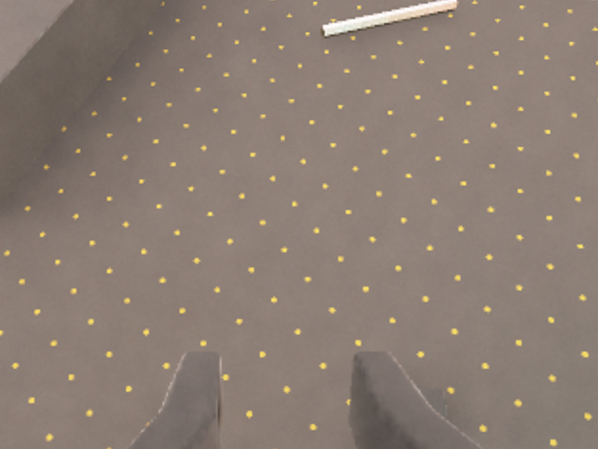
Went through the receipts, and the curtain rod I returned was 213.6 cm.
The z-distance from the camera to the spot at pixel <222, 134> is 27.1 cm.
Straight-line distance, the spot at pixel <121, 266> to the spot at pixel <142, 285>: 1.4 cm.
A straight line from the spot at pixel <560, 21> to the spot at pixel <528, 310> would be 17.2 cm long.
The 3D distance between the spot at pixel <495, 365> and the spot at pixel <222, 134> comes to 16.1 cm.
